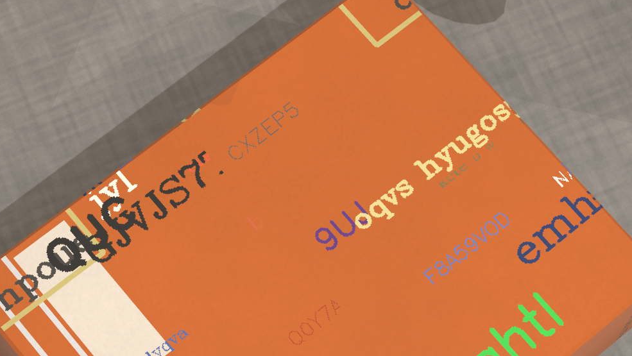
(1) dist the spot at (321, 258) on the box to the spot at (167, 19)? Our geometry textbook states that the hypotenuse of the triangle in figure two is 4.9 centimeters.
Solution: Roughly 9.2 centimeters.
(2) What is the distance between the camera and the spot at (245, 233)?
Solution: Roughly 45.7 centimeters.
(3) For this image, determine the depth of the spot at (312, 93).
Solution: Roughly 46.9 centimeters.
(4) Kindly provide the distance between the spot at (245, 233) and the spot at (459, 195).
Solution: Roughly 4.8 centimeters.
